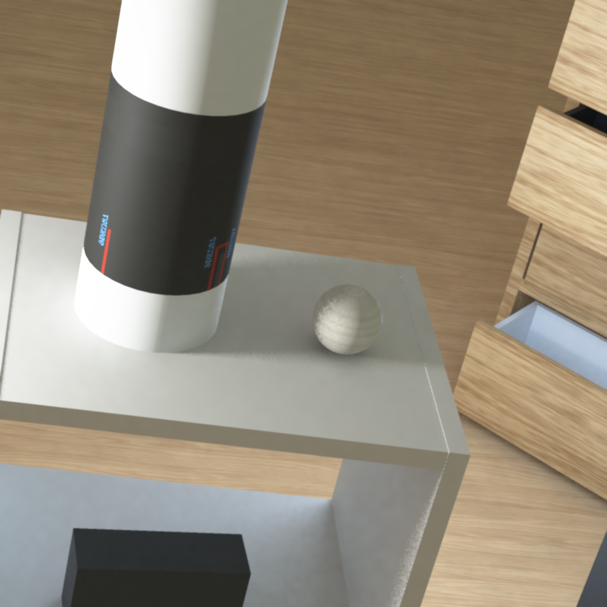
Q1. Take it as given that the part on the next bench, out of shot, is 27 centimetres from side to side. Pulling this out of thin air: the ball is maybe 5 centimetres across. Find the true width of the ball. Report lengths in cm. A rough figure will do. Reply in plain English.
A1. My estimate is 4 centimetres.

